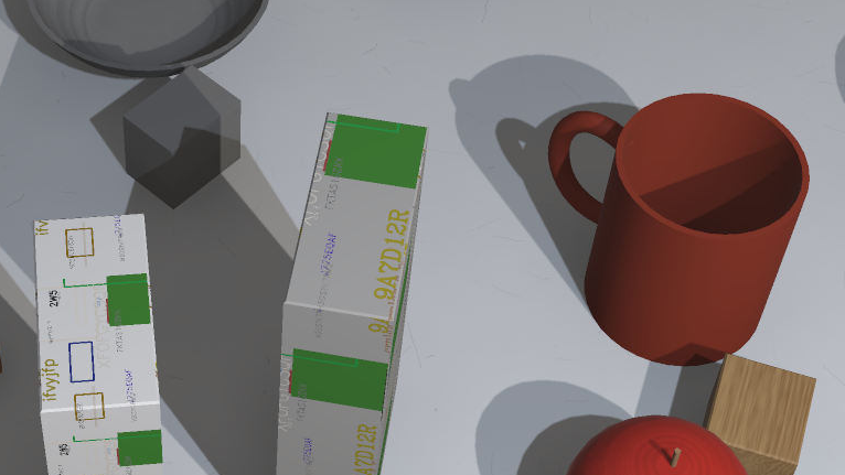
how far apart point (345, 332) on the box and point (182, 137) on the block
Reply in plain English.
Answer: I get 24.1 centimetres.
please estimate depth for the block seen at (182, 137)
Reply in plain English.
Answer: Depth: 91.4 centimetres.
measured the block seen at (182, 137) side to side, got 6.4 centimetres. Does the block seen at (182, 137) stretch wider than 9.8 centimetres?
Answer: No
